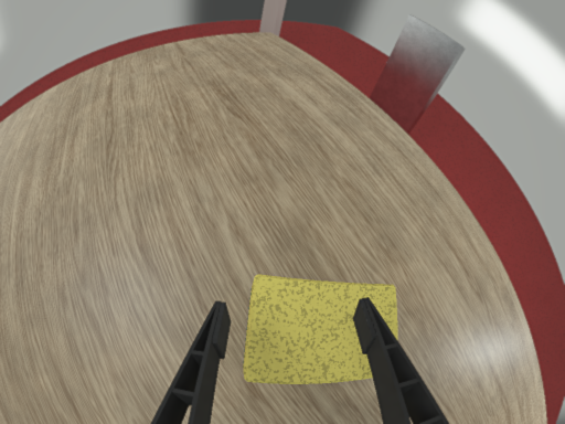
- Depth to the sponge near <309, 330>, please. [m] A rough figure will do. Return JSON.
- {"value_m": 0.12}
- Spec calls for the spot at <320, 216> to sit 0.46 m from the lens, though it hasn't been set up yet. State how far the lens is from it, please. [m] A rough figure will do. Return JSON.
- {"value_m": 0.21}
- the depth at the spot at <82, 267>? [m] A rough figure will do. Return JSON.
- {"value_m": 0.14}
